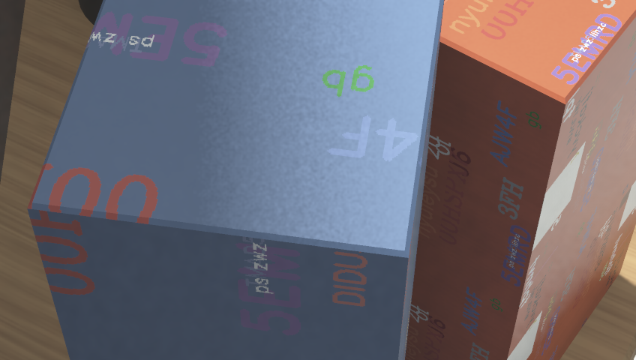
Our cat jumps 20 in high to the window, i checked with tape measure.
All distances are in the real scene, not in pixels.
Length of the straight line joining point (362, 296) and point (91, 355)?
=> roughly 2.5 in
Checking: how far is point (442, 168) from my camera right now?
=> roughly 12.1 in
